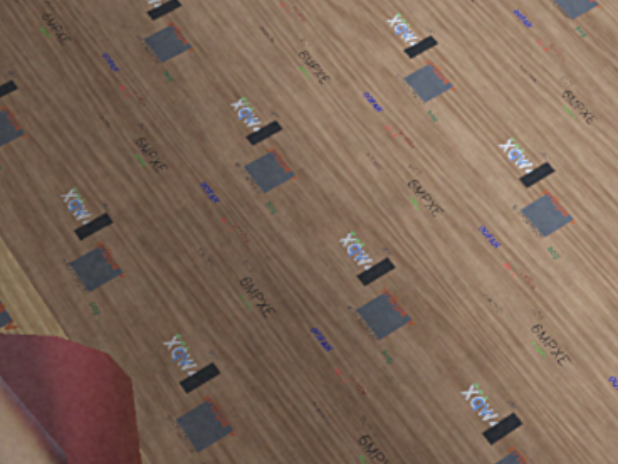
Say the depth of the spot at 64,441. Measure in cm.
46.1 centimeters
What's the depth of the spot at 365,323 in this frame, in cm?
135.9 centimeters
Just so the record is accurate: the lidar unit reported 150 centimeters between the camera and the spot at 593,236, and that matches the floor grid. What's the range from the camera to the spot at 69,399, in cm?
50.3 centimeters
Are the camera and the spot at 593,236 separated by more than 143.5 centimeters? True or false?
True
